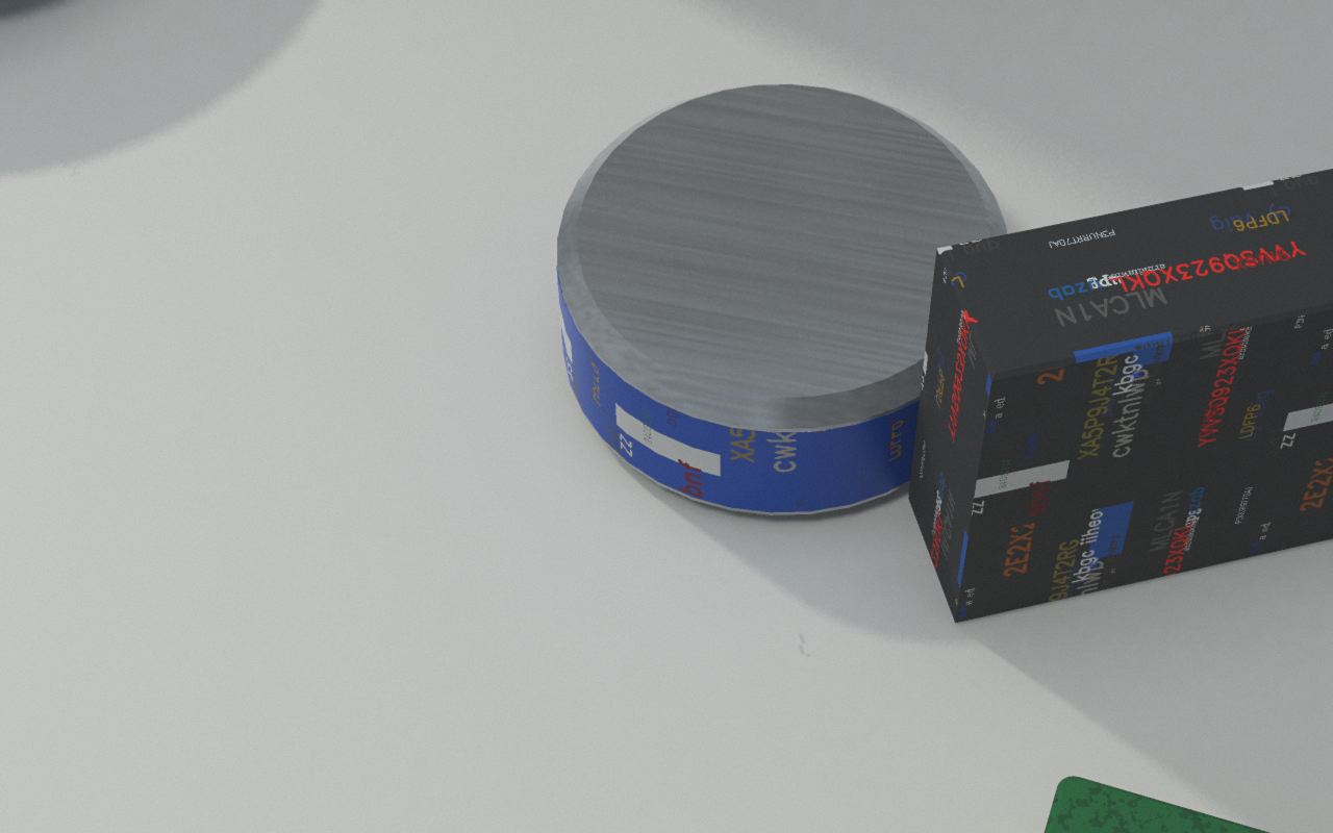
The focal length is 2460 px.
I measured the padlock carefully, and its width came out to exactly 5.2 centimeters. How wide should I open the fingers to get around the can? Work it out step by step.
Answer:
Depth ≈ 45.2 cm
Edge pixels: (563, 214), (924, 354)
Size in the image = √((924 − 563)² + (354 − 214)²) = 387 px
Actual size = depth × size in the image / focal length = 45.2 × 387 / 2460 = 7.1 cm
